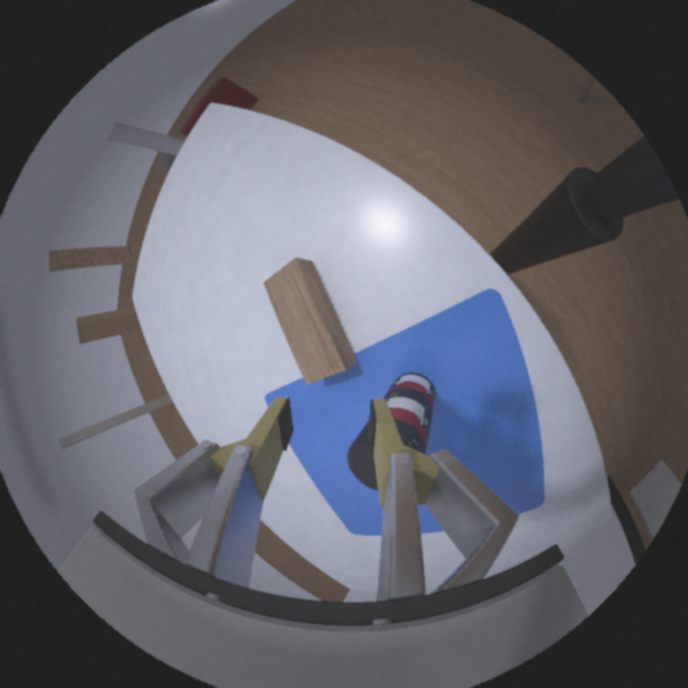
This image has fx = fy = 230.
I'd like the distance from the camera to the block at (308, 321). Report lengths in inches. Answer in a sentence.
The camera is 9.7 in from the block at (308, 321).

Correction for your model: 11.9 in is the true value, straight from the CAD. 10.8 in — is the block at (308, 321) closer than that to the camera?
No

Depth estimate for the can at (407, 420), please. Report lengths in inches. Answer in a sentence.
That's 7.2 in.

